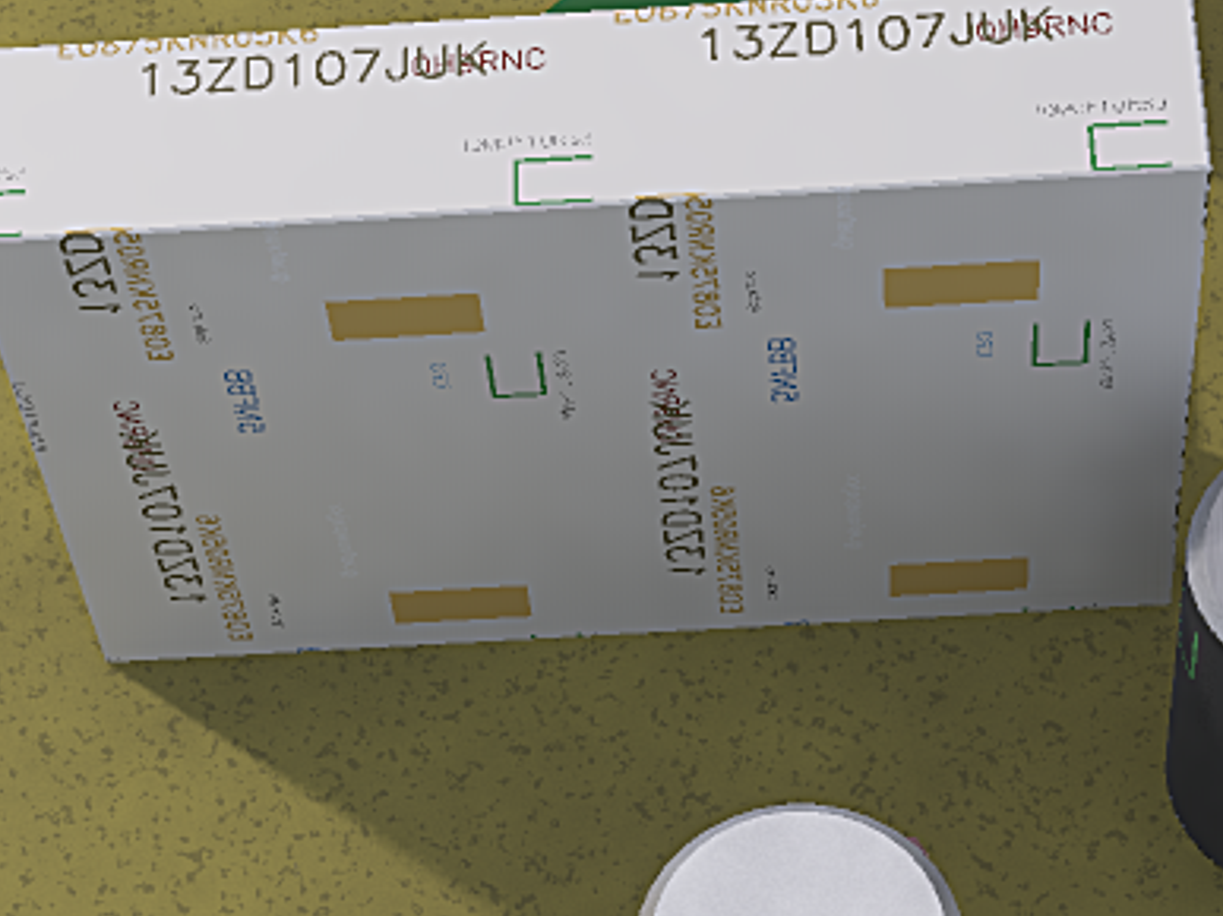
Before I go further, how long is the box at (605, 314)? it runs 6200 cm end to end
It looks closer to 27.9 cm, so I'd double-check that 6200 cm.
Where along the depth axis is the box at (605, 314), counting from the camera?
97.3 cm
